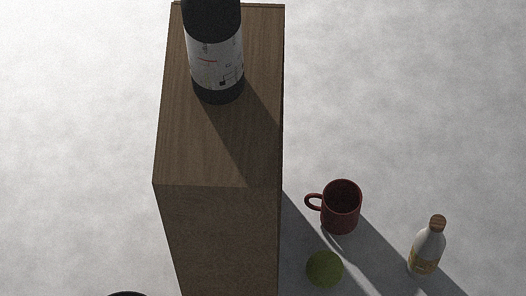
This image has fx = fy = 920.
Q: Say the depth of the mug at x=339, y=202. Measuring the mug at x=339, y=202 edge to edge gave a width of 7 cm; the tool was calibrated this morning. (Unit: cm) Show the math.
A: Actual size ≈ 7.0 cm (as stated)
Opposite edges: (320, 217), (362, 195)
Size in pixels = sqrt((362 - 320)^2 + (217 - 195)^2) = 47 px
Distance = focal length * actual size / size in pixels = 920 * 7.0 / 47 = 137.0 cm
